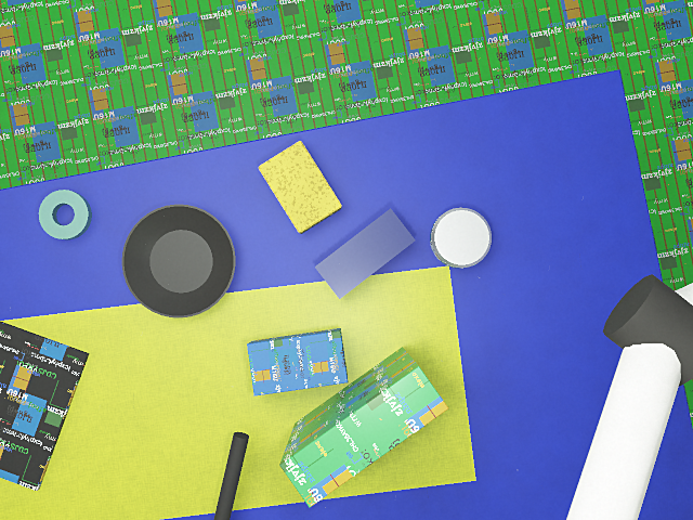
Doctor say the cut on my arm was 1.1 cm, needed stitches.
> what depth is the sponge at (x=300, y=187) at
125.1 cm
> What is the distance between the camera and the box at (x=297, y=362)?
120.4 cm
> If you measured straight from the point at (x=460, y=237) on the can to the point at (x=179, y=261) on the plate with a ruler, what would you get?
40.4 cm
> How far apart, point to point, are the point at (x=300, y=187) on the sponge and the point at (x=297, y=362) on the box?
24.5 cm
